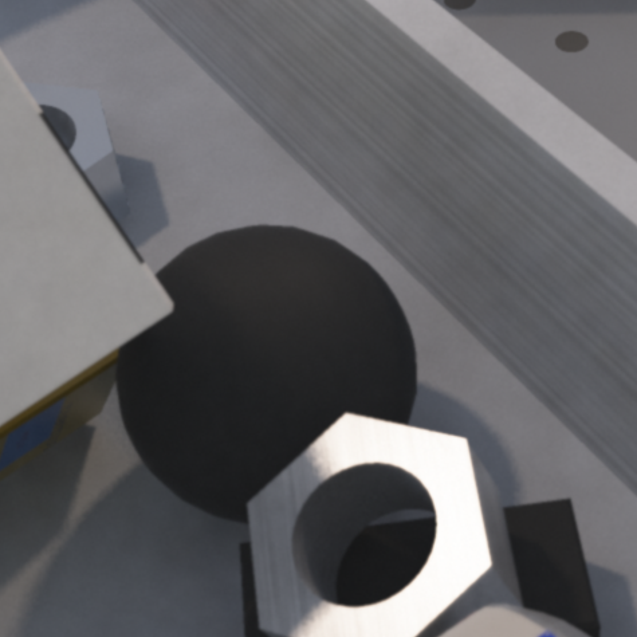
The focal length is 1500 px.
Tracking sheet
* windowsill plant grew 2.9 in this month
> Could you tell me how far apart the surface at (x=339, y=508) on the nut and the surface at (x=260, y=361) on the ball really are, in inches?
1.1 in
